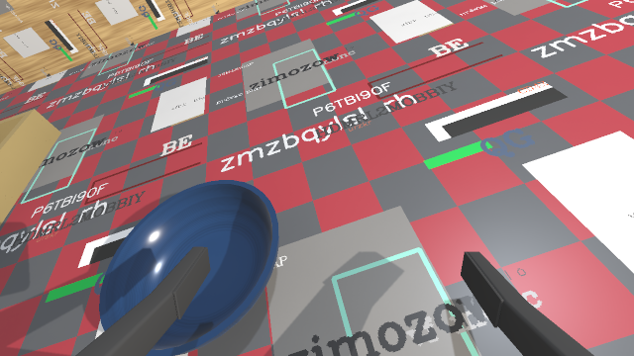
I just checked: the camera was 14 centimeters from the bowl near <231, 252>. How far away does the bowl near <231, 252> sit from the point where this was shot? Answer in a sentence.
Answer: That's given as 14 centimeters.
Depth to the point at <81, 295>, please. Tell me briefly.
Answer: 15 centimeters from the camera.
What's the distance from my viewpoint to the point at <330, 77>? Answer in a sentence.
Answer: The camera is 22.4 centimeters from the point at <330, 77>.
